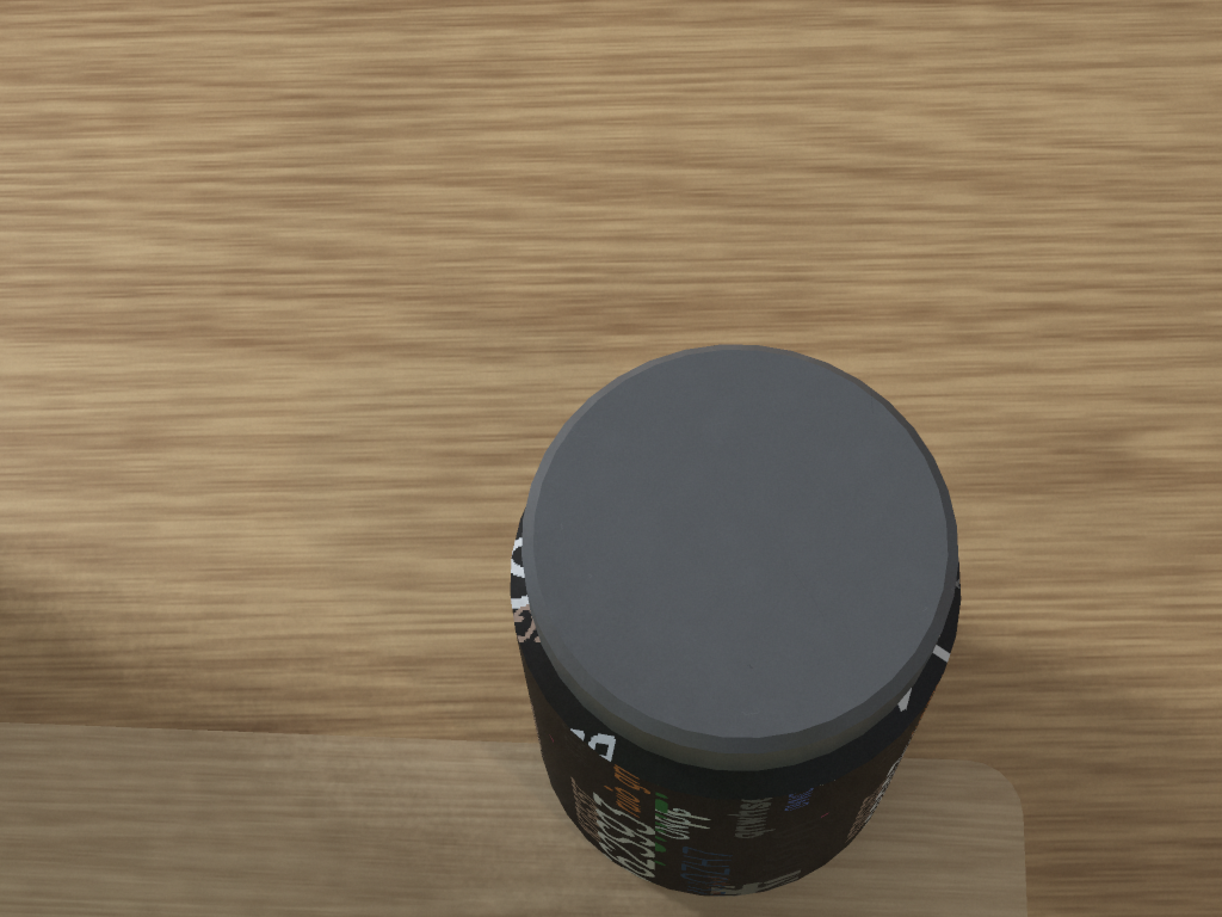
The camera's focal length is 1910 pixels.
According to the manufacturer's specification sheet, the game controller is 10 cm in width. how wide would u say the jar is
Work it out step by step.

Distance from the camera ≈ 31.1 cm
Endpoints: (514, 547), (936, 688)
Apparent size = √((936 − 514)² + (688 − 547)²) = 445 px
Real size = distance from the camera × apparent size / focal length = 31.1 × 445 / 1910 = 7.2 cm
